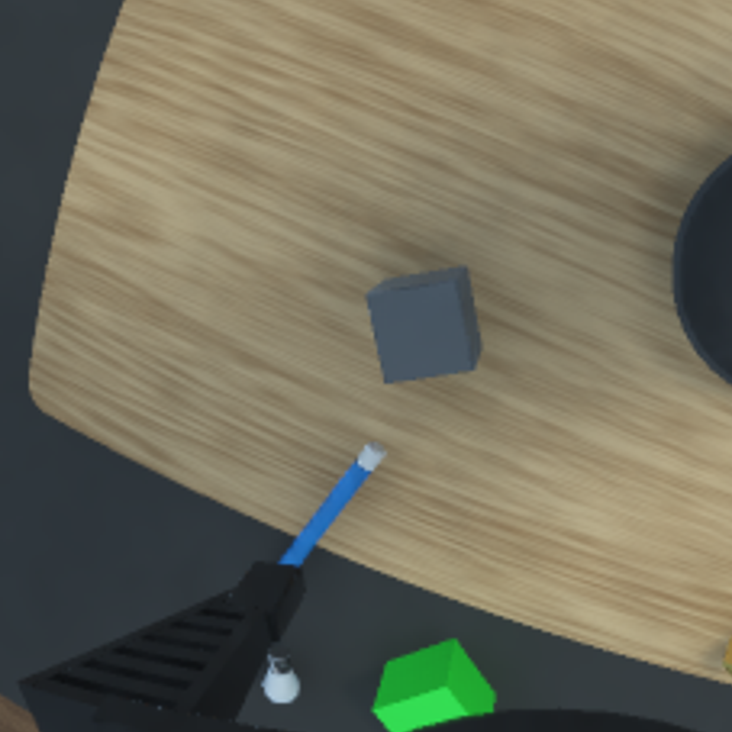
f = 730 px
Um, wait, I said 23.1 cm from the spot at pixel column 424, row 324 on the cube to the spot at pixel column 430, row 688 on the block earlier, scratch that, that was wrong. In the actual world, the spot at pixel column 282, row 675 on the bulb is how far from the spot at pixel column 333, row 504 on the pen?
11.4 cm
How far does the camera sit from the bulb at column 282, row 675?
37.4 cm
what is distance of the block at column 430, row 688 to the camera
32.9 cm
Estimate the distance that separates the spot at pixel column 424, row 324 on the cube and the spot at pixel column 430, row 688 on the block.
18 cm
